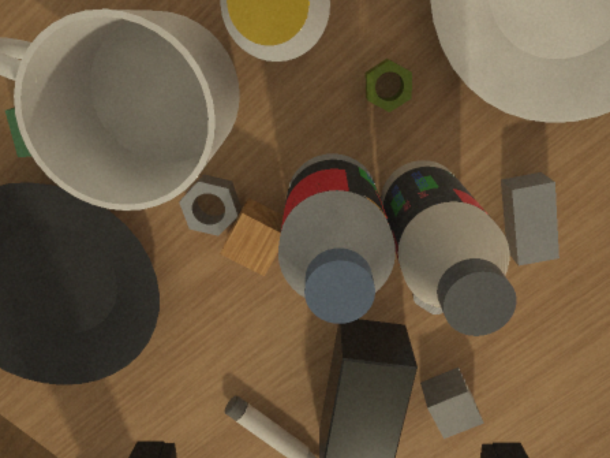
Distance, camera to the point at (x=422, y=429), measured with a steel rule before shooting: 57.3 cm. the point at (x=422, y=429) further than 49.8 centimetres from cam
yes
